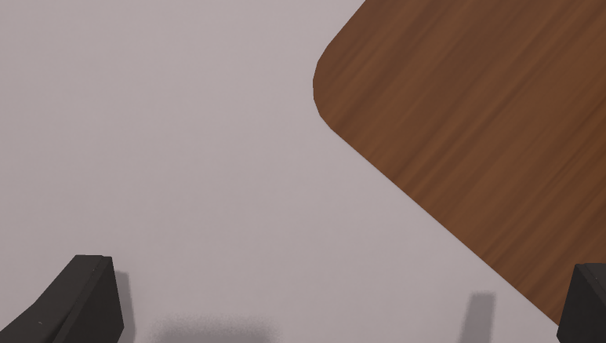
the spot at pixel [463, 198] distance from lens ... 0.173 m
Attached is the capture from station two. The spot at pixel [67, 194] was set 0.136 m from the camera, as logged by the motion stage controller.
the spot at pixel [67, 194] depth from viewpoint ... 0.136 m
